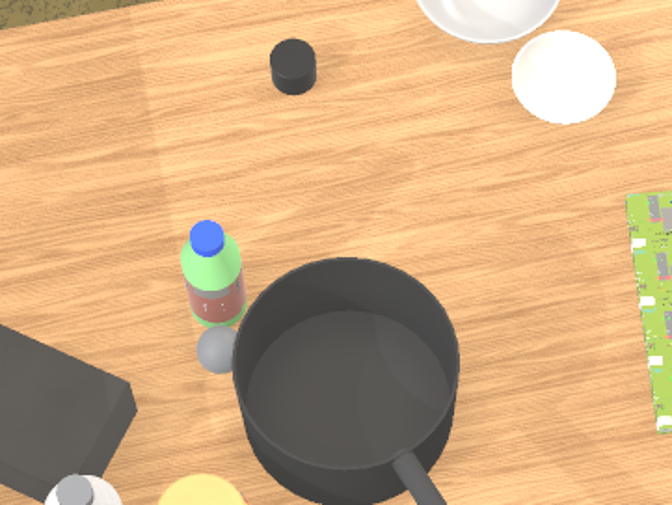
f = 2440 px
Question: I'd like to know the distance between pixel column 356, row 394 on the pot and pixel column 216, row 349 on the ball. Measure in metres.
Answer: 0.14

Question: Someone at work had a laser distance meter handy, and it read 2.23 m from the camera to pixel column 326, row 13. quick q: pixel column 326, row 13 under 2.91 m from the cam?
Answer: yes

